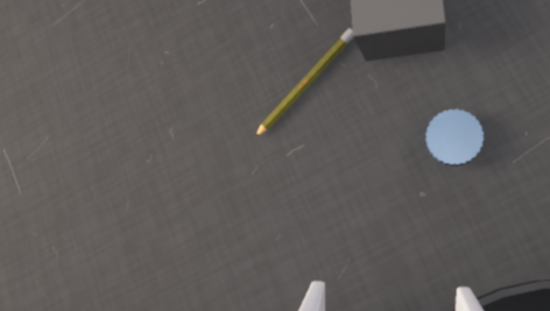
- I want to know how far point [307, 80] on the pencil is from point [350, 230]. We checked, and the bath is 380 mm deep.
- 104 mm
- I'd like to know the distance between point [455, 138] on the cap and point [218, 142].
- 165 mm
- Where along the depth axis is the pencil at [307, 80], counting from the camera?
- 262 mm
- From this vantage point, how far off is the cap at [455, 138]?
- 210 mm
